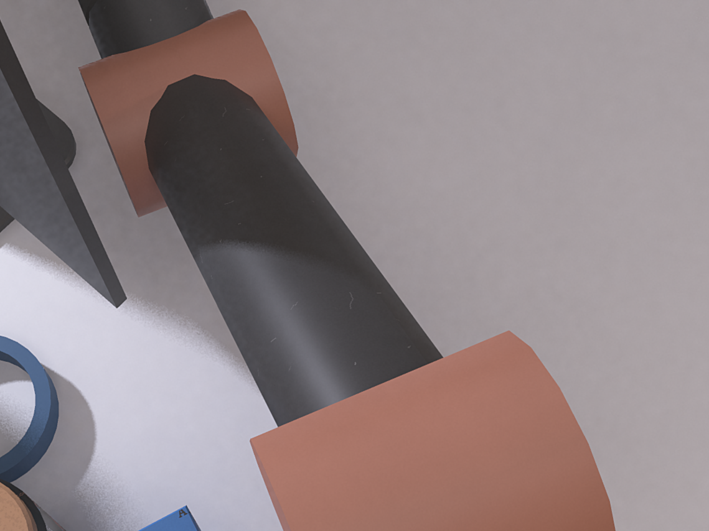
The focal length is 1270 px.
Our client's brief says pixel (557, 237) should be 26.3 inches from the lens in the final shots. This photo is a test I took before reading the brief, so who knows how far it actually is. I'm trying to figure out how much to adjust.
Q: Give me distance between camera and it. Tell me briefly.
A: I'd estimate 33.6 inches.
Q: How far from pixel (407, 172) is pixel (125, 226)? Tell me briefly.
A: Roughly 7.7 inches.
